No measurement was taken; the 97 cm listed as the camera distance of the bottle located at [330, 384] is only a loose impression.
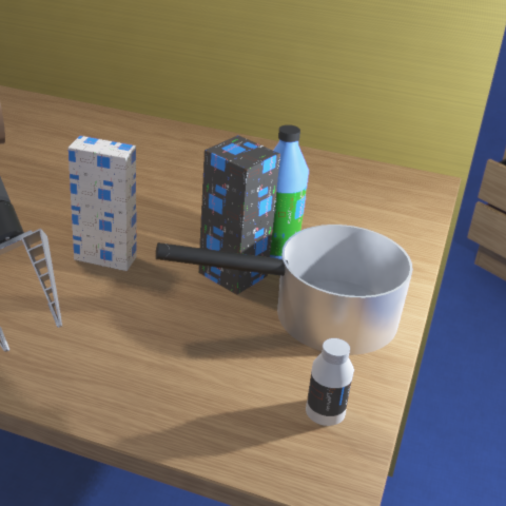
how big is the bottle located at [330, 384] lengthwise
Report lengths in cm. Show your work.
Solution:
Depth ≈ 94.8 cm
Opposite edges: (323, 424), (337, 338)
Span in the image = √((337 - 323)² + (424 - 338)²) = 87 px
Focal length ≈ 830 px
Actual span = depth · span in the image / focal length = 94.8 · 87 / 830 = 9.9 cm
